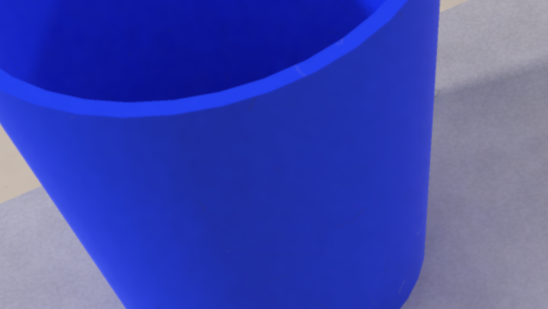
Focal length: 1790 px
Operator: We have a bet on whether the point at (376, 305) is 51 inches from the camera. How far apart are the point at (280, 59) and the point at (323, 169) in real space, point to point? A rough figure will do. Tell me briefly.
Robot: Roughly 3 inches.
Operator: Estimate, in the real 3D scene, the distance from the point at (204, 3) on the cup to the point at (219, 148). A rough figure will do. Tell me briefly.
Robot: About 3 inches apart.
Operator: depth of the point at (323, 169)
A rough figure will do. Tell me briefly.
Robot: Close to 11 inches.
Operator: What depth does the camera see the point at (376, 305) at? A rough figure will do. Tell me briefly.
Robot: Somewhere near 12 inches.
